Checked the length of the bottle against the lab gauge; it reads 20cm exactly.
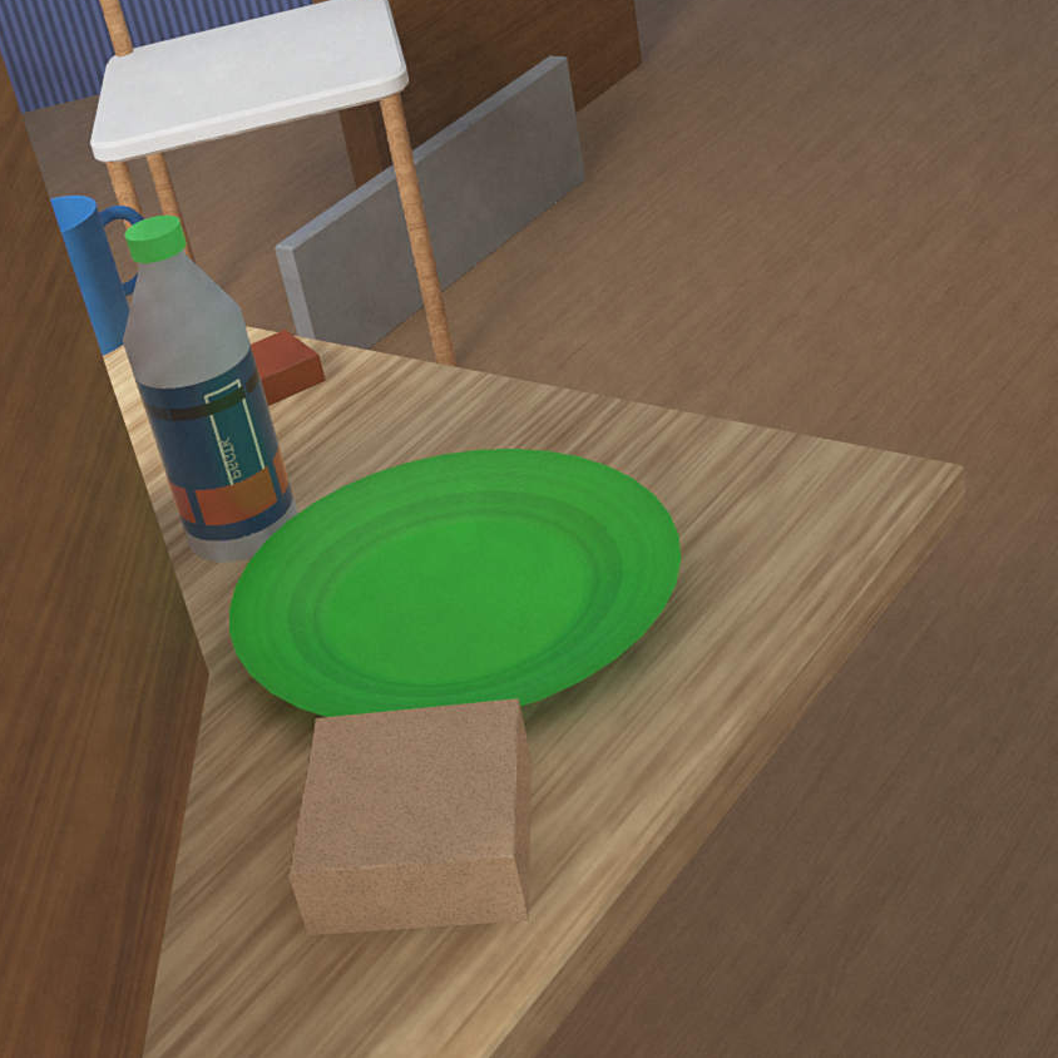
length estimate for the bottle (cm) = 20
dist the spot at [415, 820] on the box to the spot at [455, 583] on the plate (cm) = 21
